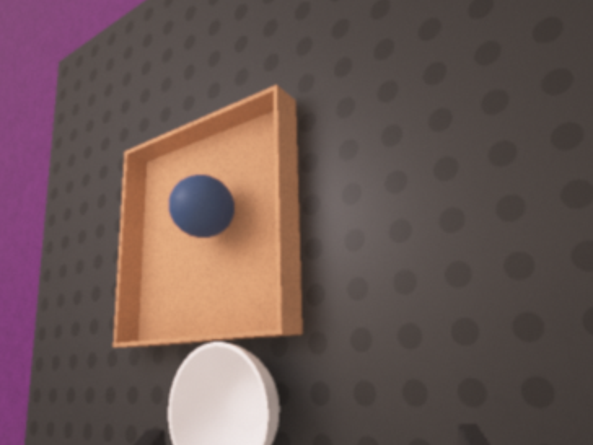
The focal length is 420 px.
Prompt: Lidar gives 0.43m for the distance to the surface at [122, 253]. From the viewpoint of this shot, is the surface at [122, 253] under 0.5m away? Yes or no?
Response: Yes

